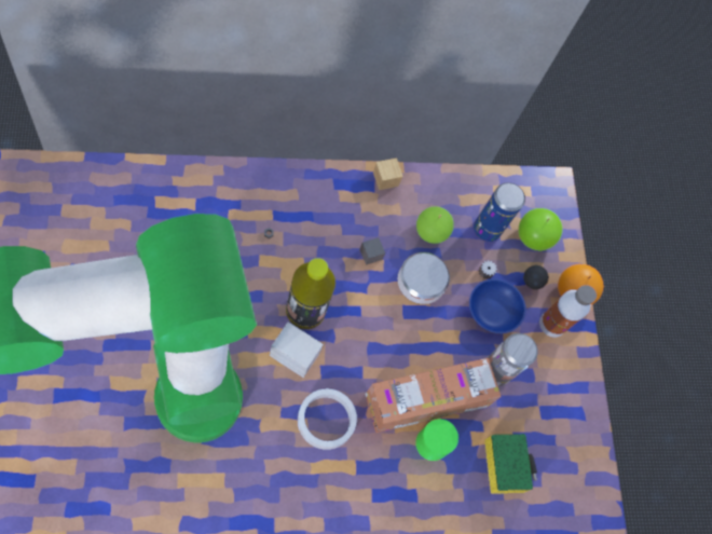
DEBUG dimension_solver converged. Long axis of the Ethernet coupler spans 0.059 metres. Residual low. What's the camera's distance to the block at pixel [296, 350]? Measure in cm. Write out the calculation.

Physical size ≈ 6.9 cm
Edges: (277, 337), (313, 361)
Size in pixels = √((313 − 277)² + (361 − 337)²) = 43 px
Focal length ≈ 860 px
Depth = focal length × physical size ÷ size in pixels = 860 × 6.9 ÷ 43 = 138.0 cm
